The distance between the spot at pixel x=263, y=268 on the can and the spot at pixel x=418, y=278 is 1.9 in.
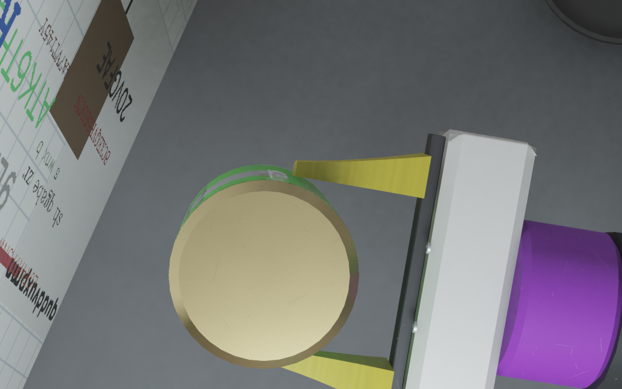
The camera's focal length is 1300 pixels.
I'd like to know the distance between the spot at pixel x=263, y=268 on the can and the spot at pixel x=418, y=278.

Using the given value, 1.9 in.

